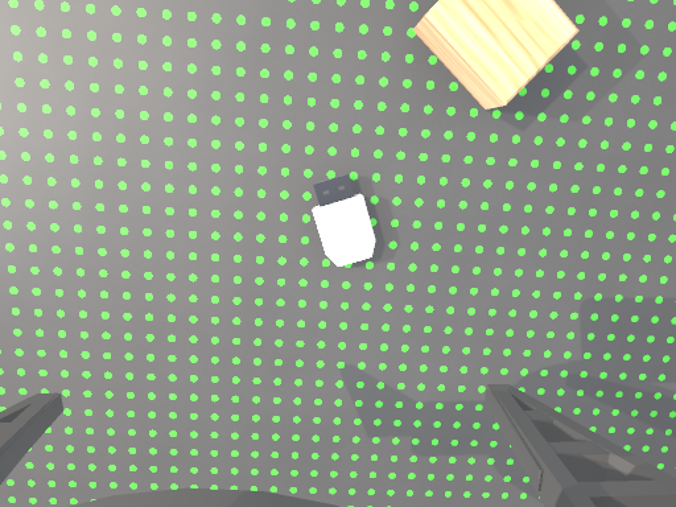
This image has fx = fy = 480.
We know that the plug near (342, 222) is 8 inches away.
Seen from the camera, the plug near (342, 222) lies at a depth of 8 inches.
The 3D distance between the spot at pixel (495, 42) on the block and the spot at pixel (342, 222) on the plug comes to 3.5 inches.
